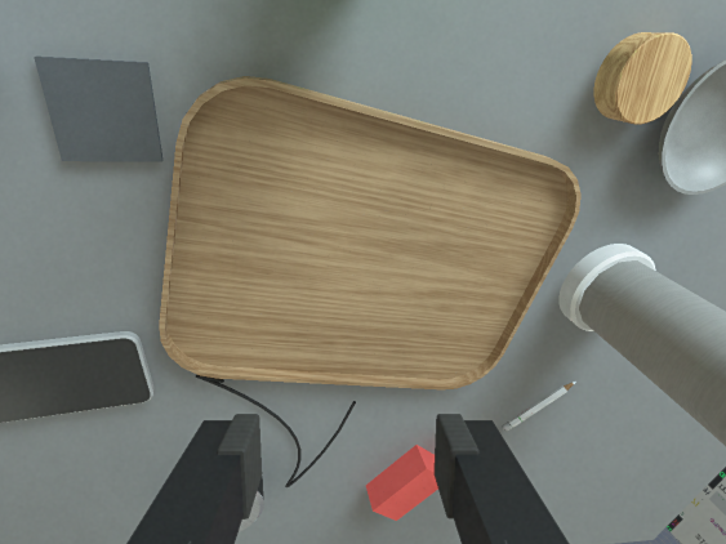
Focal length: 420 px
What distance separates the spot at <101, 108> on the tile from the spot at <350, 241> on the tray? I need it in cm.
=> 18.3
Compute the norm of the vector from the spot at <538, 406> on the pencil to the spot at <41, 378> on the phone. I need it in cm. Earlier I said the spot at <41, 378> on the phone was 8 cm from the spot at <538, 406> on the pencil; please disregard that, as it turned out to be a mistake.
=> 48.8
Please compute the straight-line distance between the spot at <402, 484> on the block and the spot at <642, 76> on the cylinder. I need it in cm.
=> 43.2
